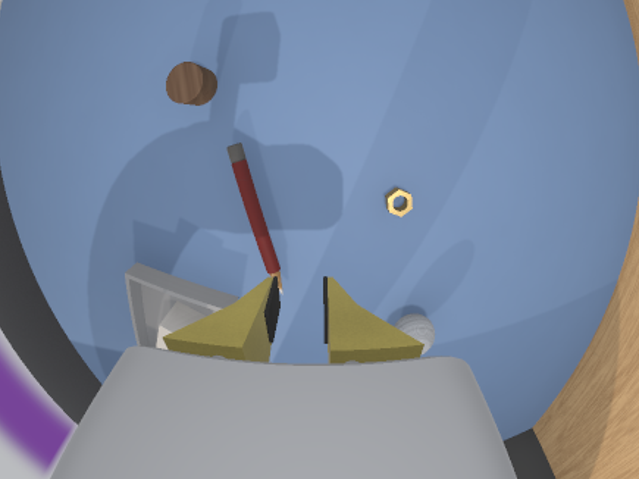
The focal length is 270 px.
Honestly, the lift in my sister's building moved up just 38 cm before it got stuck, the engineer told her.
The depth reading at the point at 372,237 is 22 cm.
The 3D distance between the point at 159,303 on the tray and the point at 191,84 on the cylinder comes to 23 cm.
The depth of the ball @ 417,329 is 22 cm.
